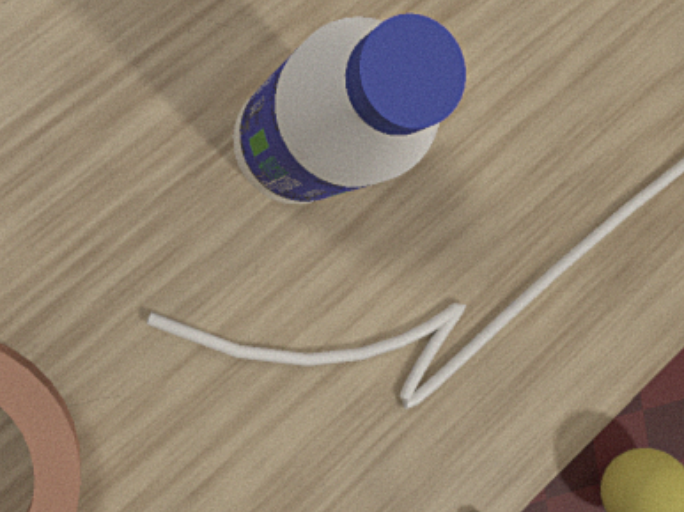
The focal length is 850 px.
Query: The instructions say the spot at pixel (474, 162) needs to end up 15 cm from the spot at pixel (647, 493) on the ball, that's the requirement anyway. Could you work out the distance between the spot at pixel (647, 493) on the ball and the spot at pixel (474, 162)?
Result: about 16 cm
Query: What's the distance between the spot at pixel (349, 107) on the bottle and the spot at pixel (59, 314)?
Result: about 15 cm
